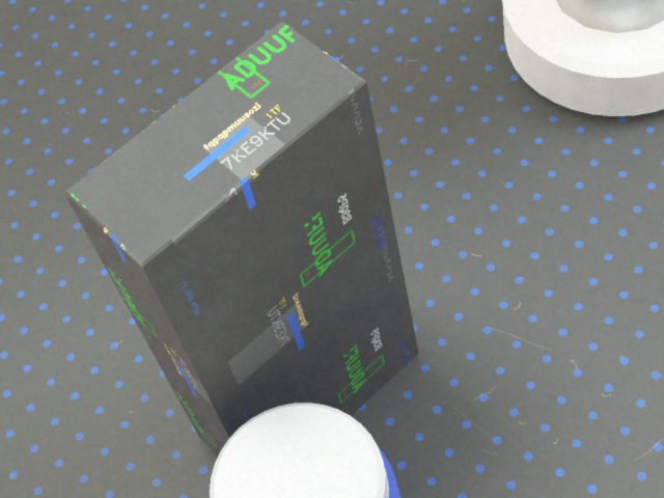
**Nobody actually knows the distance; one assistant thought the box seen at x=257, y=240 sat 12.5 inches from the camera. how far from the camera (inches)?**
15.9 inches

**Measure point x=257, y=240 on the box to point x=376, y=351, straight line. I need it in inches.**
4.8 inches

